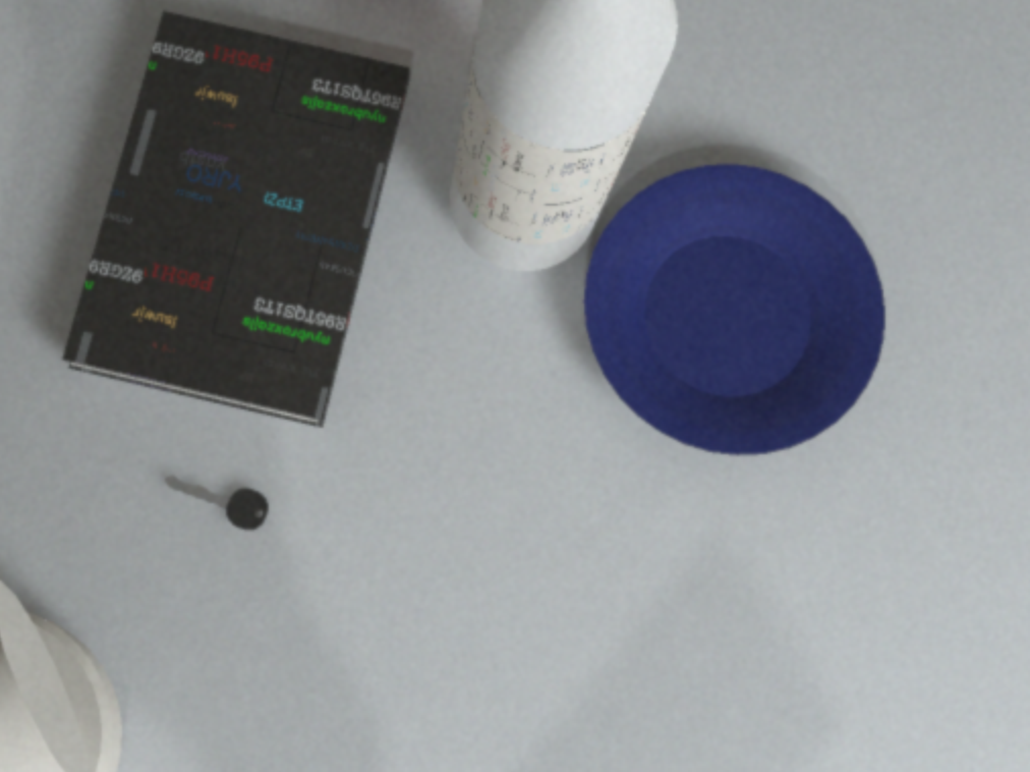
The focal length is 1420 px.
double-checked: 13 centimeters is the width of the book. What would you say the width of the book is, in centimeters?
Measured across, the book comes to 13 centimeters.

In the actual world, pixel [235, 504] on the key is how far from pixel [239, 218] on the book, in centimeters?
Straight-line distance, pixel [235, 504] on the key to pixel [239, 218] on the book: 14.1 centimeters.

